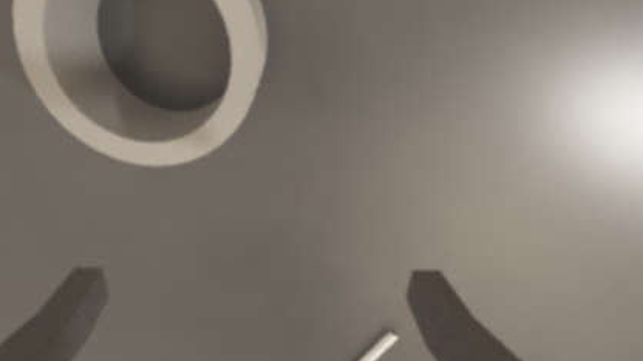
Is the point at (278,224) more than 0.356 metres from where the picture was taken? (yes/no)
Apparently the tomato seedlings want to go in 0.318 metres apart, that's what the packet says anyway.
no

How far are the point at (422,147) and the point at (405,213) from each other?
0.044 metres

